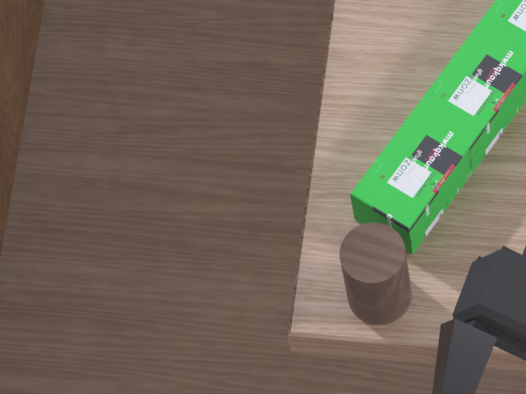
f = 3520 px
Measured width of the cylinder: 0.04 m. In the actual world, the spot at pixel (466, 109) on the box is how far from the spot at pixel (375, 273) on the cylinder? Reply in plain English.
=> Measured point to point, the spot at pixel (466, 109) on the box and the spot at pixel (375, 273) on the cylinder are 0.14 m apart.
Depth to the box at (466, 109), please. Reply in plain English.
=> The z-distance from the camera to the box at (466, 109) is 2.27 m.
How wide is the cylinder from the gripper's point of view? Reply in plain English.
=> Measured across, the cylinder comes to 0.04 m.
